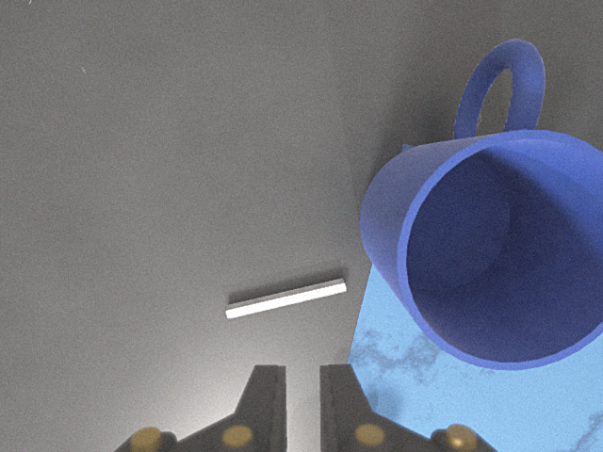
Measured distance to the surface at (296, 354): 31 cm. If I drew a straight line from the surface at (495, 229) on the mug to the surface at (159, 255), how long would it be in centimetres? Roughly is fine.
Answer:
25 cm
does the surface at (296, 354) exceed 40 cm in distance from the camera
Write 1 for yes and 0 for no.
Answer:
0
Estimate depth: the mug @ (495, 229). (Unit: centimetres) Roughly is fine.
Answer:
29 cm
